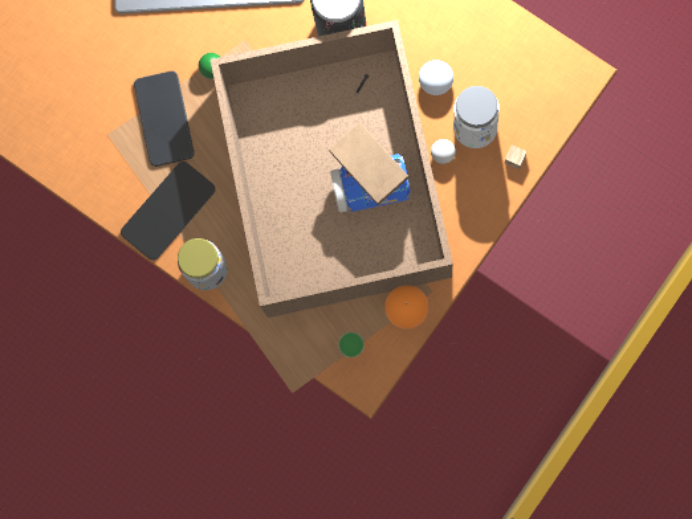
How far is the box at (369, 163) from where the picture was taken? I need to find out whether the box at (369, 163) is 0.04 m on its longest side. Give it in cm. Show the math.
Physical size ≈ 11.4 cm
Edge pixels: (344, 137), (393, 190)
Apparent size = √((393 - 344)² + (190 - 137)²) = 72 px
Focal length ≈ 1690 px
Depth = focal length · physical size / apparent size = 1690 · 11.4 / 72 = 267.6 cm
